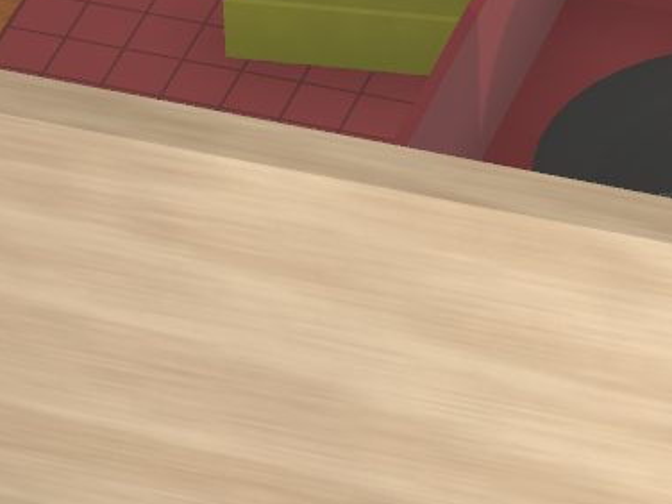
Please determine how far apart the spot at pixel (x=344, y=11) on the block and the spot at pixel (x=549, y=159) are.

12 centimeters.

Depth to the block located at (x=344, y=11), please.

241 centimeters.

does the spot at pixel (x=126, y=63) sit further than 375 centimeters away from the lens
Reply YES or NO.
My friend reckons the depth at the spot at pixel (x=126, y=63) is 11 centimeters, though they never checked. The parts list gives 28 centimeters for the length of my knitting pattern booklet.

NO.

